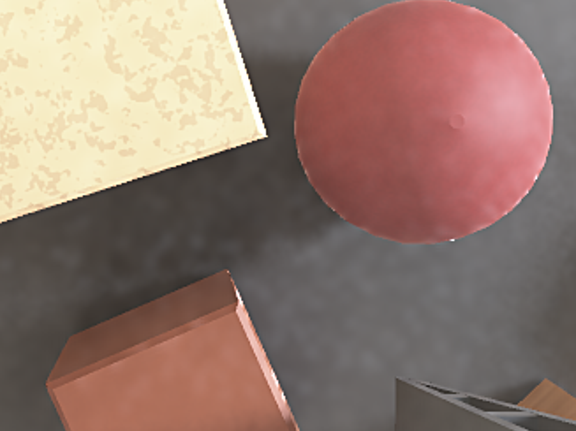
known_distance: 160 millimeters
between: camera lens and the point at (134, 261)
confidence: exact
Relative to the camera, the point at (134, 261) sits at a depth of 160 millimeters.
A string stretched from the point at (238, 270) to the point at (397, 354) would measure 33 millimeters.
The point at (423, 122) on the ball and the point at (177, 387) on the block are 53 millimeters apart.
